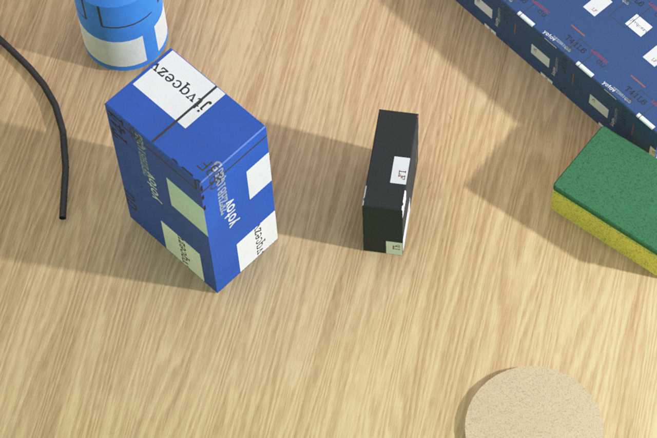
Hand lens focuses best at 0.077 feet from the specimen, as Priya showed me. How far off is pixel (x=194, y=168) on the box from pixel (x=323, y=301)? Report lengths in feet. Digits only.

0.6

